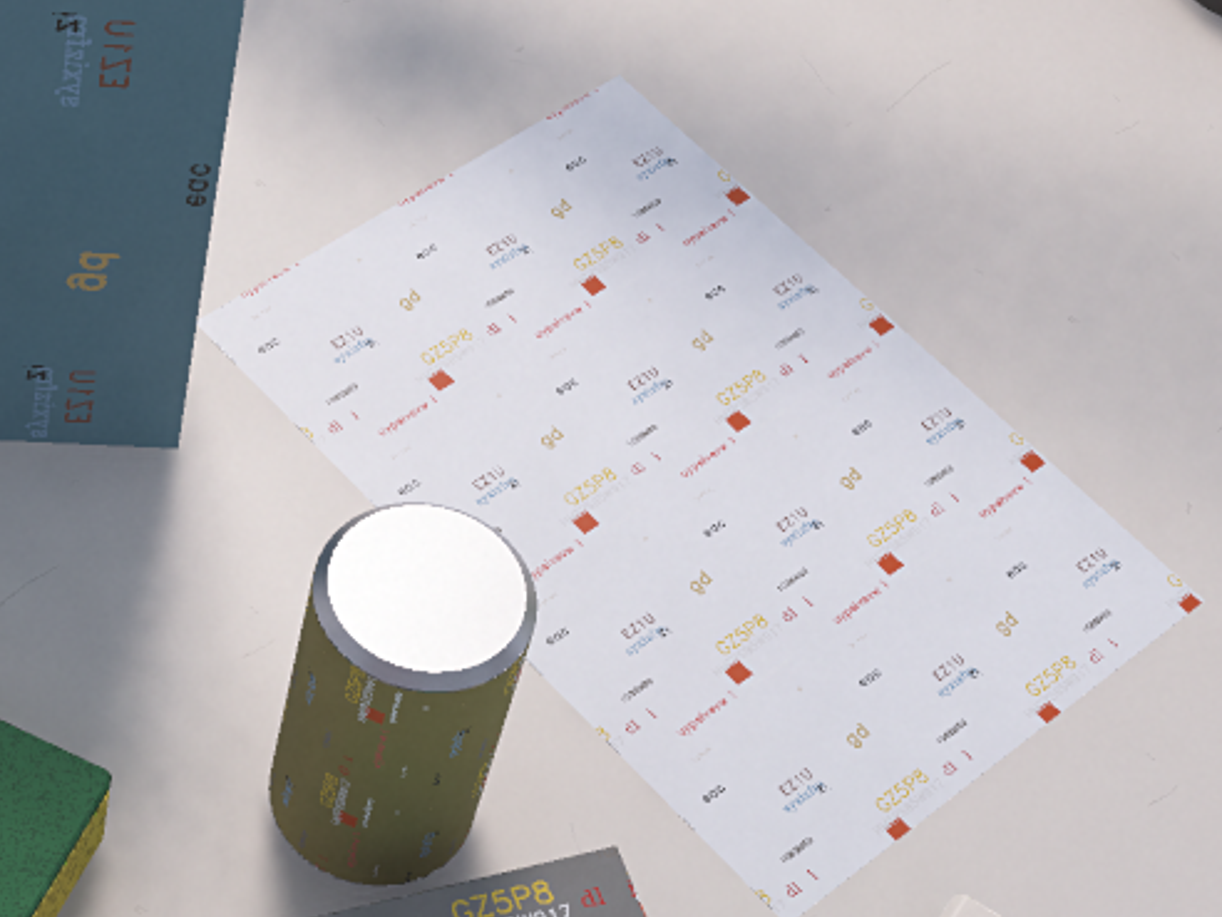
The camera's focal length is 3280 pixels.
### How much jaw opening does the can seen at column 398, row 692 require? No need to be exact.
0.06 metres

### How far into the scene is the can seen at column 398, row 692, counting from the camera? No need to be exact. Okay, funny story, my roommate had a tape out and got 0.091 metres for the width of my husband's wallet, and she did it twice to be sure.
0.93 metres

